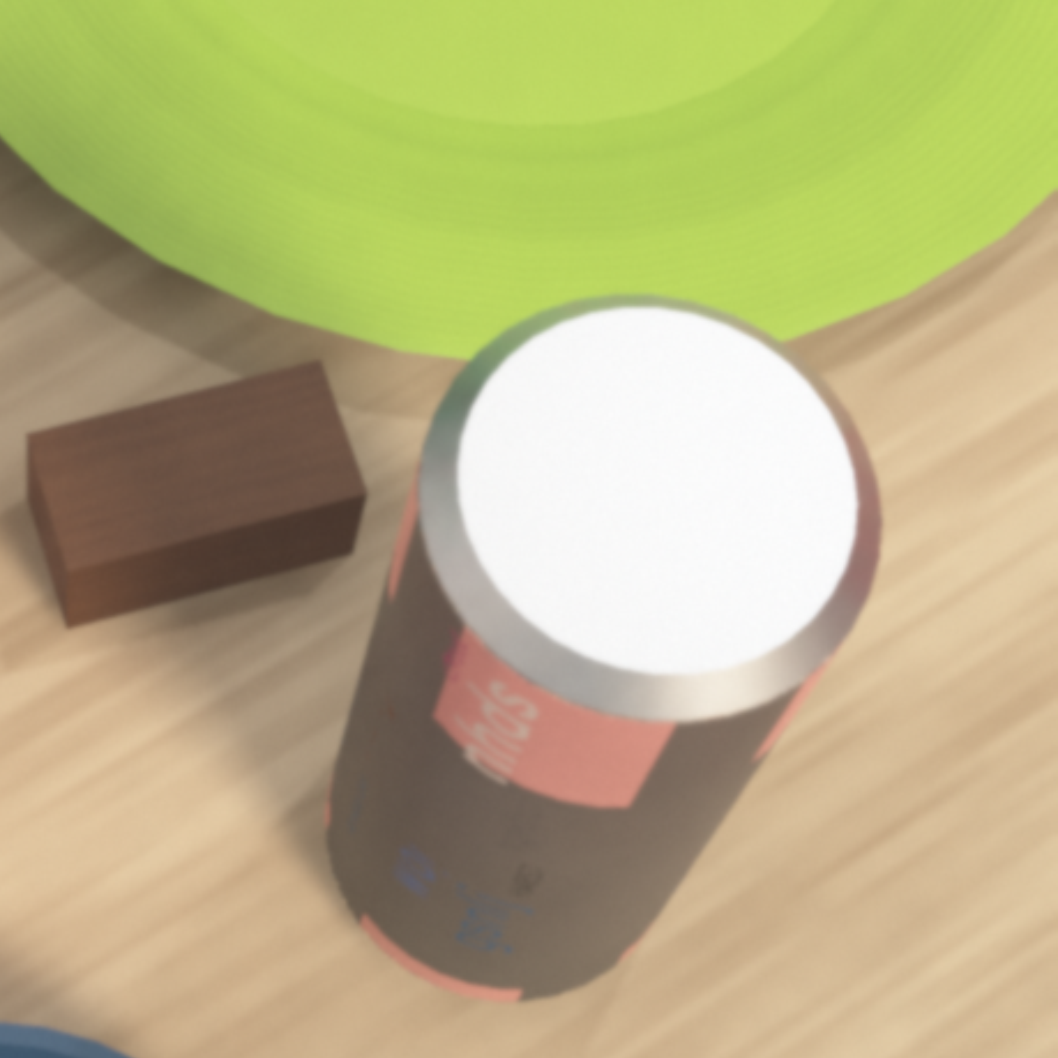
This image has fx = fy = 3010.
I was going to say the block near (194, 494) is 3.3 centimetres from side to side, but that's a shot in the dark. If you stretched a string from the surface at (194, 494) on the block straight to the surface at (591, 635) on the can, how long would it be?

The distance from the surface at (194, 494) on the block to the surface at (591, 635) on the can is 13.2 centimetres.

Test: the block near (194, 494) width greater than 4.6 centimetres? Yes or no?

No

